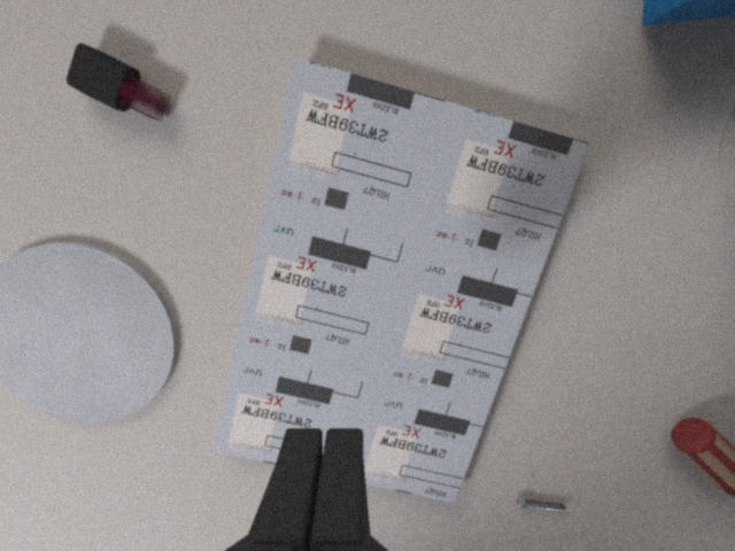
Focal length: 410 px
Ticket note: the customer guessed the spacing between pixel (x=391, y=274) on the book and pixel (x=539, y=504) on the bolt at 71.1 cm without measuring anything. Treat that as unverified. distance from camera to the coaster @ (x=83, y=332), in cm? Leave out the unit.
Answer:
19.5
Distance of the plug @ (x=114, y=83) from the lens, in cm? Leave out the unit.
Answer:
16.2
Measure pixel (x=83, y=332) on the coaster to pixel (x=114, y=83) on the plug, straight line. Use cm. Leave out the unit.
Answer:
11.4
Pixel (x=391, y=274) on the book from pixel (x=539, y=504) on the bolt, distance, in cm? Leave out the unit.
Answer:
15.4
